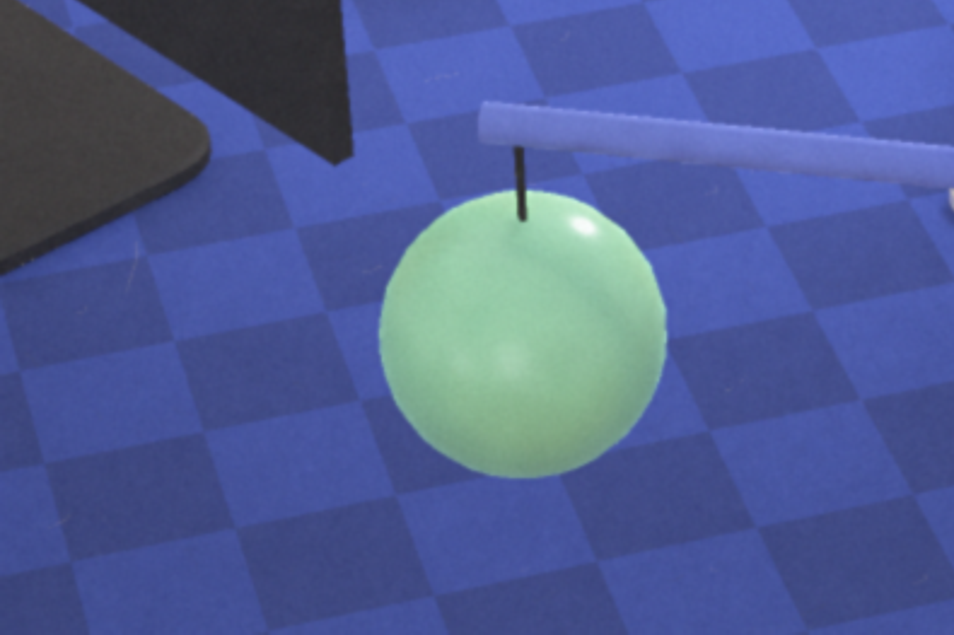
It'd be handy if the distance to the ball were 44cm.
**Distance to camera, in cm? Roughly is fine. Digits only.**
93

